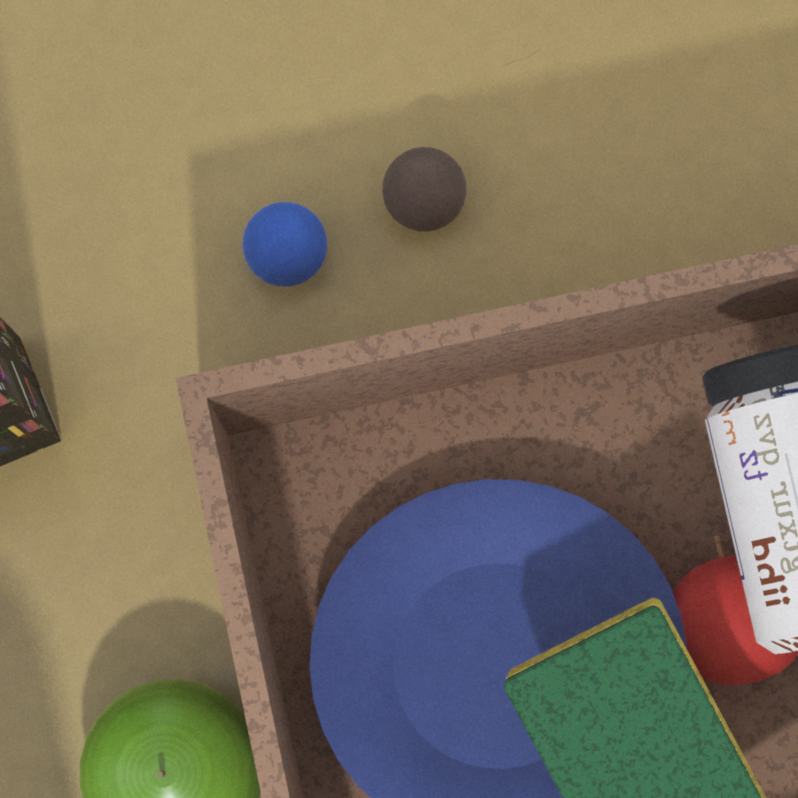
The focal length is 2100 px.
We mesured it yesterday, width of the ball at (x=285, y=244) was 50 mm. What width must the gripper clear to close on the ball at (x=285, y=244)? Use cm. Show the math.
Actual size ≈ 5.0 cm (given)
There's nothing to calculate: the width is 5.0 cm.
